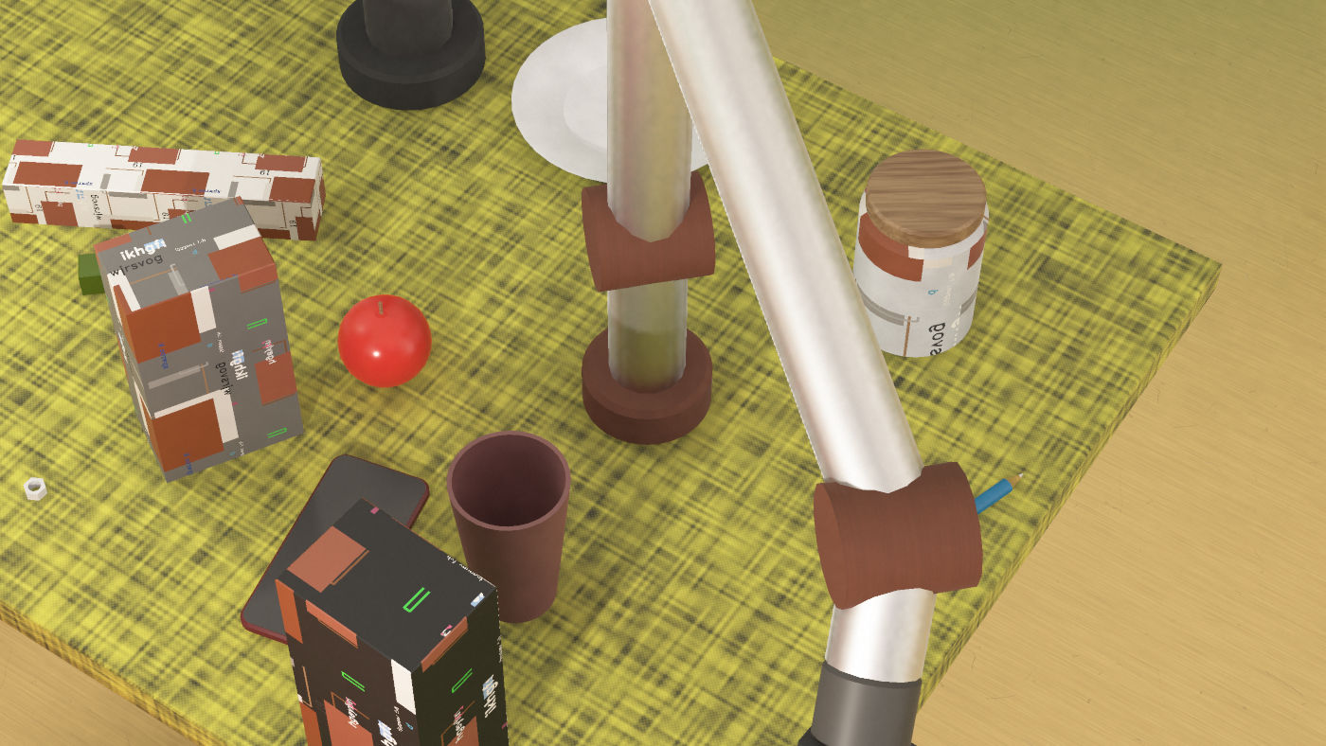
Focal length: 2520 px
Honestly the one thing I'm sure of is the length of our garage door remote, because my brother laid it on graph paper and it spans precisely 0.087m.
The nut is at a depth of 1.62m.
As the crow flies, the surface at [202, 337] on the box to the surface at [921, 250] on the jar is 0.46m.
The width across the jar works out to 0.08m.
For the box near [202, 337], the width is 0.1m.
